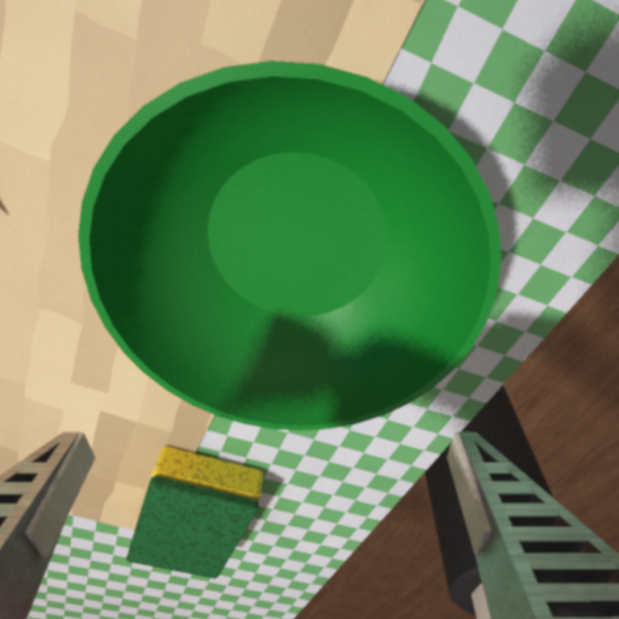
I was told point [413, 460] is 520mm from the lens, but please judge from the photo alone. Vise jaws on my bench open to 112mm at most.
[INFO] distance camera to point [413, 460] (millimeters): 240
